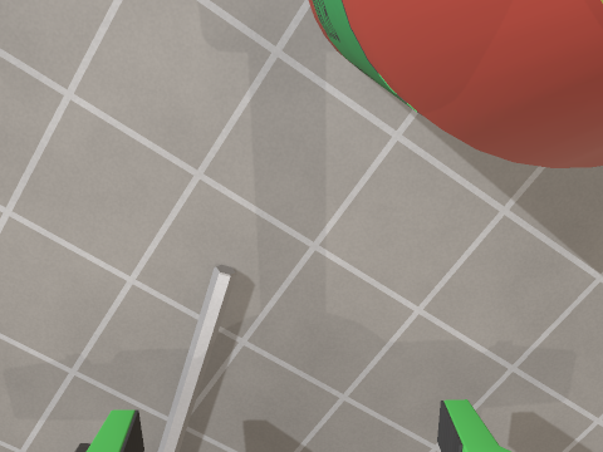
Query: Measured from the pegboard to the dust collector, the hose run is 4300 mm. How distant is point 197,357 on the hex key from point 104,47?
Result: 85 mm
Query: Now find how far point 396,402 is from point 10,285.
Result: Somewhere around 118 mm.
